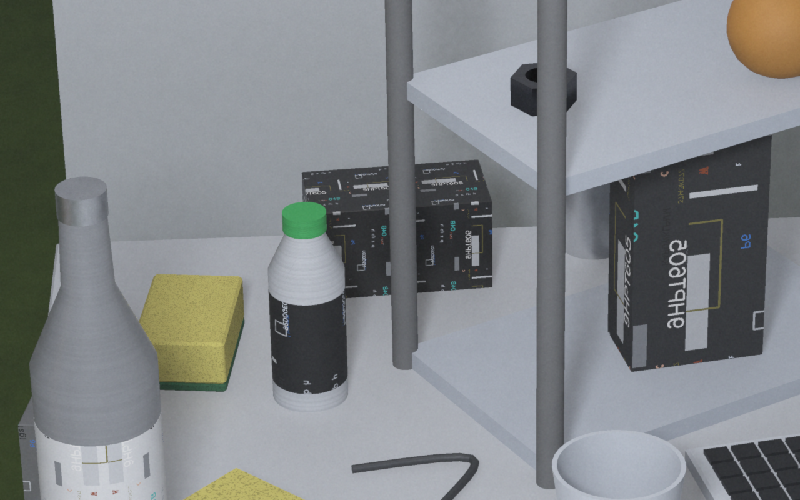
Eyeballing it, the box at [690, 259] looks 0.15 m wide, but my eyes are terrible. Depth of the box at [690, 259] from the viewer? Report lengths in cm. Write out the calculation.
Actual span ≈ 11.0 cm
Edge pixels: (608, 251), (766, 253)
Apparent span = √((766 - 608)² + (253 - 251)²) = 158 px
Focal length ≈ 3130 px
Distance = focal length · actual span / apparent span = 3130 · 11.0 / 158 = 217.9 cm
